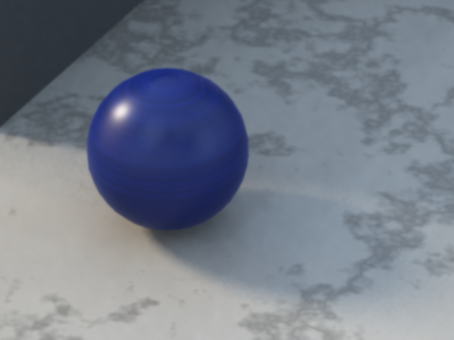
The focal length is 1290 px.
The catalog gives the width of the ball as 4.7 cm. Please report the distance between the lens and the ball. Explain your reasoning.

Physical size = 4.7 cm (given)
Edge pixels: (110, 206), (225, 91)
Size in pixels = sqrt((225 - 110)^2 + (206 - 91)^2) = 163 px
Distance = focal length * physical size / size in pixels = 1290 * 4.7 / 163 = 37.2 cm
